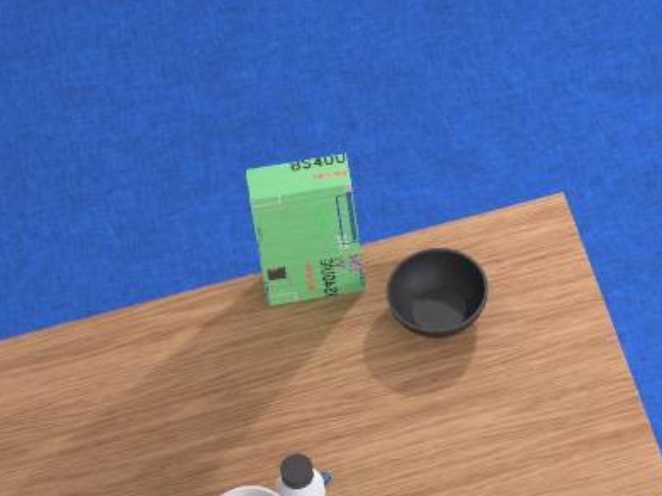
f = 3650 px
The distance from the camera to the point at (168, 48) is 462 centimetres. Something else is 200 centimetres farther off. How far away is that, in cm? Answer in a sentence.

It works out to 662 centimetres.

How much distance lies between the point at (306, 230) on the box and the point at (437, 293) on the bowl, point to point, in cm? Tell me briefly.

Straight line: 16 centimetres.

